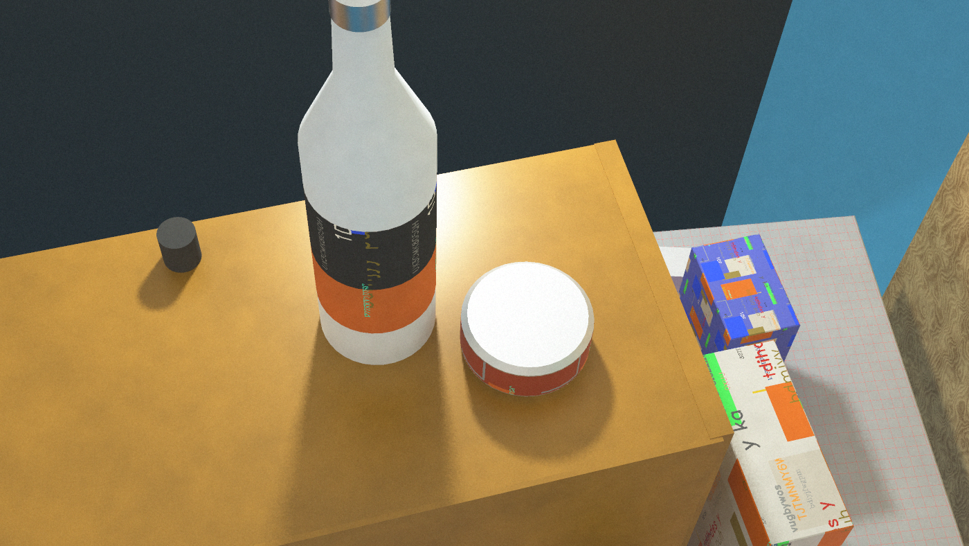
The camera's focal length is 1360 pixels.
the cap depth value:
88.6 centimetres
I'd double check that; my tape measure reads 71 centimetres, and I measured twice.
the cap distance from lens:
71 centimetres
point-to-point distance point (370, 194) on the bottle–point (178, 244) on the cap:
17.4 centimetres
